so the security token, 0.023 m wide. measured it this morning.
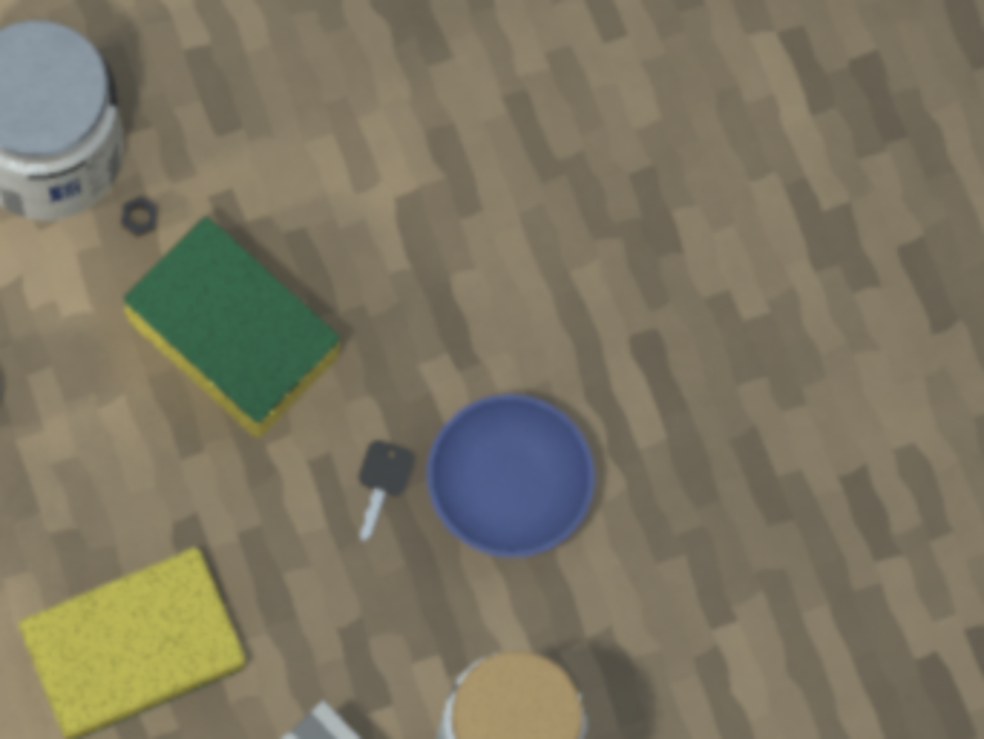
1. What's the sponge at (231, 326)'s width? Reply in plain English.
About 0.07 m.
